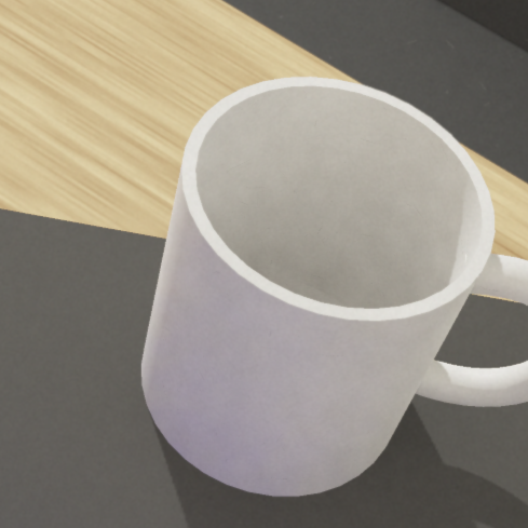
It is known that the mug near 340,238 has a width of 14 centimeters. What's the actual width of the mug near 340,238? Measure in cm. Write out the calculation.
Physical size ≈ 14.0 cm (your figure)
Answer: 14.0 cm
